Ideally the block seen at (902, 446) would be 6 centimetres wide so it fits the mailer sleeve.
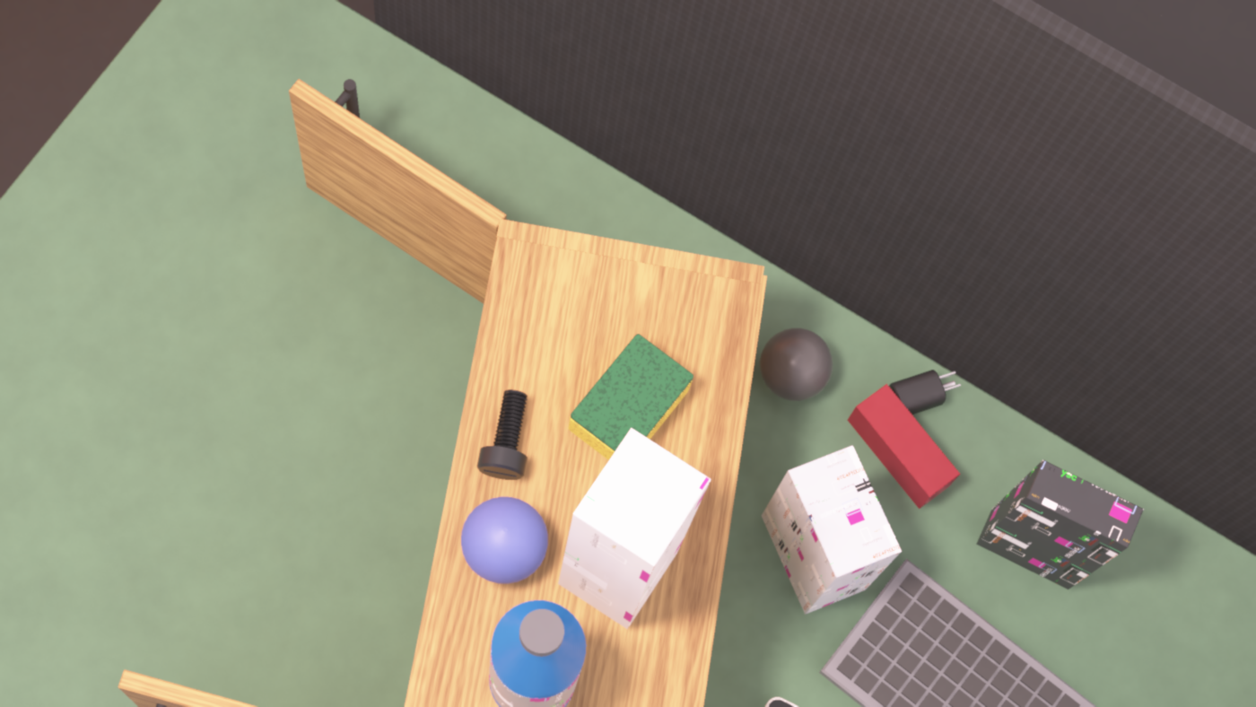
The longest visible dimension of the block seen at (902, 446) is 11 centimetres.
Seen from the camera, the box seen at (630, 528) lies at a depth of 133 centimetres.
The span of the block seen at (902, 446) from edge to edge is 5 centimetres.
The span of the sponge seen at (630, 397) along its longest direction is 9 centimetres.
